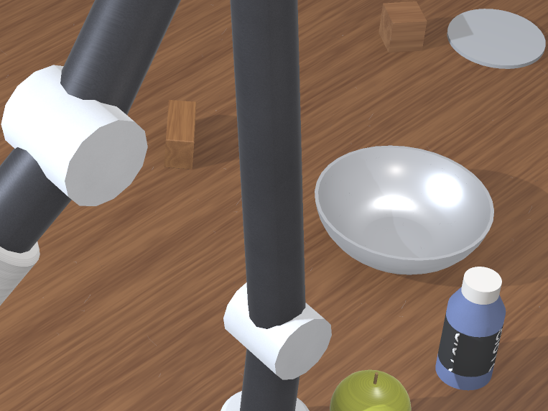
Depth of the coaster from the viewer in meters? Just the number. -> 1.94
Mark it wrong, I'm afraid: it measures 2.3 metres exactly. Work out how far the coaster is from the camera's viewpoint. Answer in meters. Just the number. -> 2.3
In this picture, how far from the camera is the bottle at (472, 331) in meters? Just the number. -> 1.8
